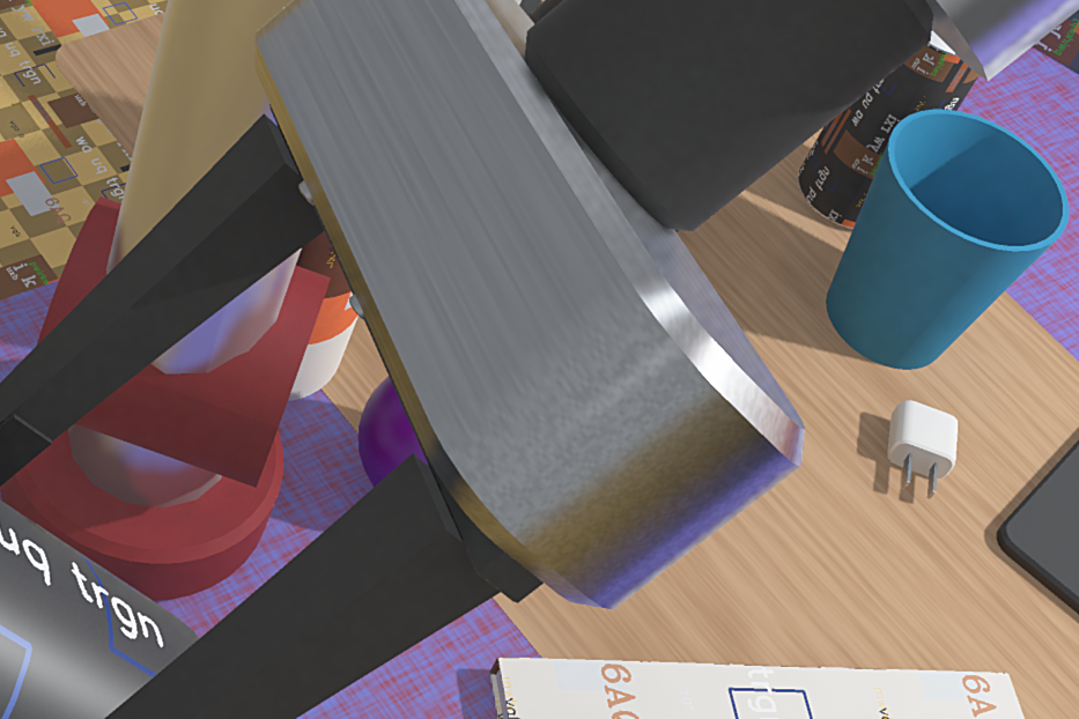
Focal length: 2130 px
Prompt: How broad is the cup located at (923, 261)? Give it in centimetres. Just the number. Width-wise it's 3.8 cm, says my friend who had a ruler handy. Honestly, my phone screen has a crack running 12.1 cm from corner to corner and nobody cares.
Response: 3.8

